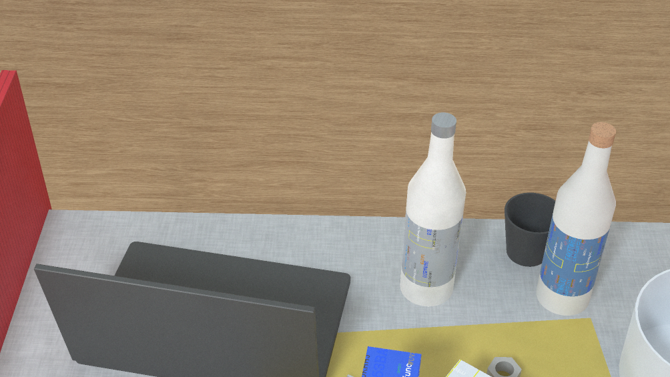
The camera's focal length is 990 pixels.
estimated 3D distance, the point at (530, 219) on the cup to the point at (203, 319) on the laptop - 550 mm
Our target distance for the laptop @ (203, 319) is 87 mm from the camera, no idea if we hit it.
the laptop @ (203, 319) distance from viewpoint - 1159 mm
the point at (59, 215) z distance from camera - 1518 mm
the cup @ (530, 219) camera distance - 1467 mm
